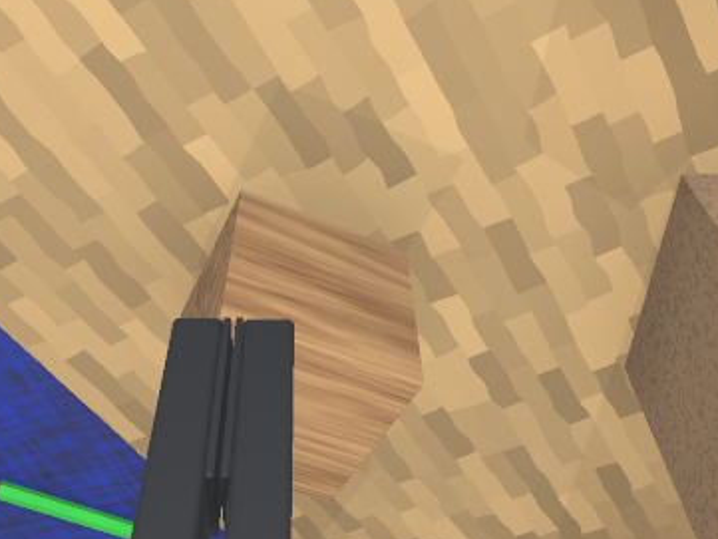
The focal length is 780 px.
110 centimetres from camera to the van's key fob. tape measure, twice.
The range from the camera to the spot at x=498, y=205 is 26 centimetres.
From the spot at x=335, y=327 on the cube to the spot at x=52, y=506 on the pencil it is 21 centimetres.
